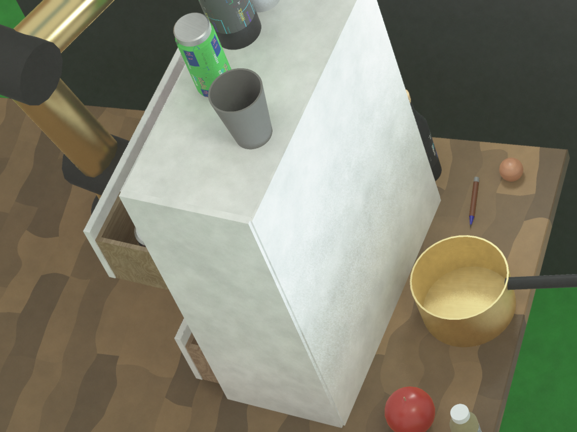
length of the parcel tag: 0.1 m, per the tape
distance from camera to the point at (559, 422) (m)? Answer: 4.5
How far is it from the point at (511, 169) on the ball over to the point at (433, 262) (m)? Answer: 0.2
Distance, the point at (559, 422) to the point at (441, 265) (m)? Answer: 0.9
